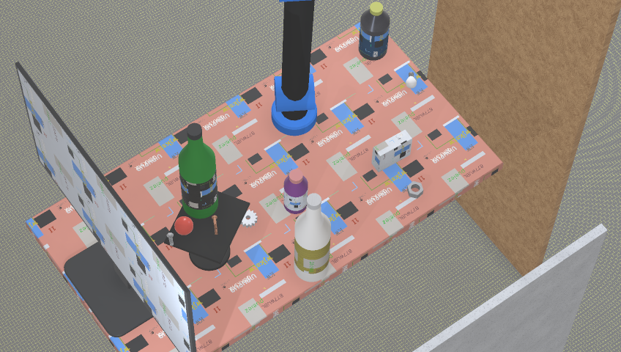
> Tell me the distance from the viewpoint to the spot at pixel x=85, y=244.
3.62 meters
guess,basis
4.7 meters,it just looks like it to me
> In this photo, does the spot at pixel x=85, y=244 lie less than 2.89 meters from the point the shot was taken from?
No
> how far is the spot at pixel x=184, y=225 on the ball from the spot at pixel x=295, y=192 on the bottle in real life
0.28 meters
